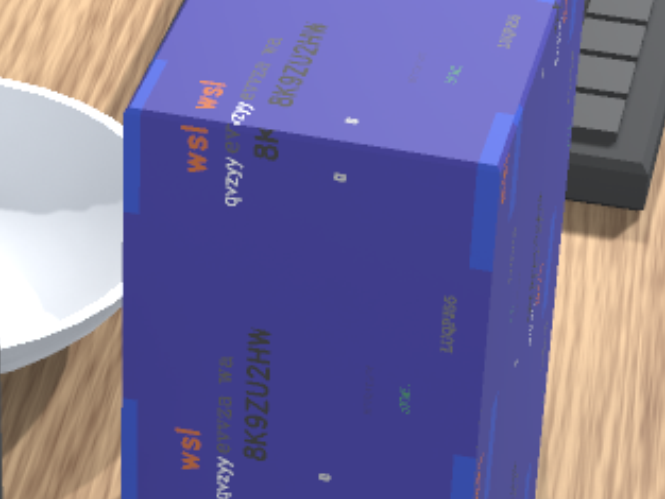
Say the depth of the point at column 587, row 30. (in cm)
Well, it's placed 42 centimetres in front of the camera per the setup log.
42 centimetres
